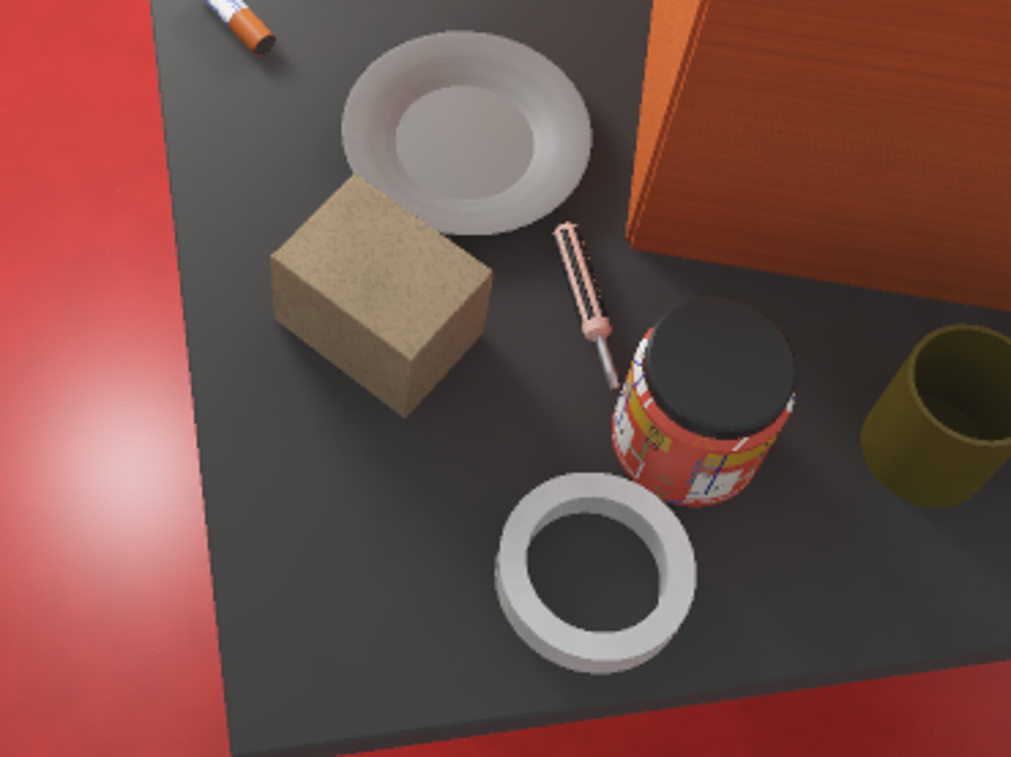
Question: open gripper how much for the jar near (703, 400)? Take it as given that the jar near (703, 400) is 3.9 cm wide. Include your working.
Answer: Actual size ≈ 3.9 cm (from the question)
There's nothing to calculate: the width is 3.9 cm.
